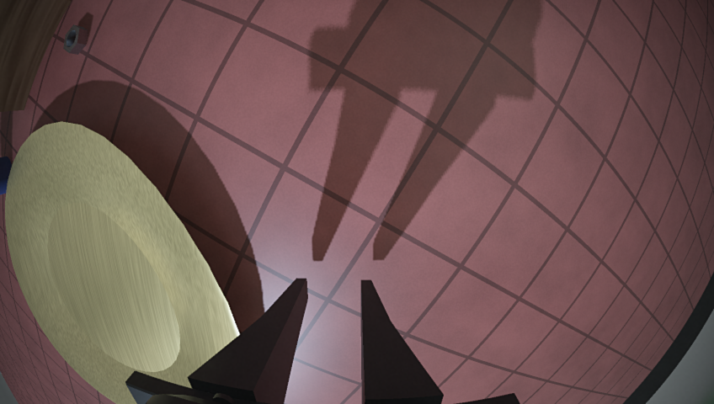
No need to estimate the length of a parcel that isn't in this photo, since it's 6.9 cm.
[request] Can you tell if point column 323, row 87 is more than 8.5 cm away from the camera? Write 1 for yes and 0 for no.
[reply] 1
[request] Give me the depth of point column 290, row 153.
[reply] approximately 12.5 cm
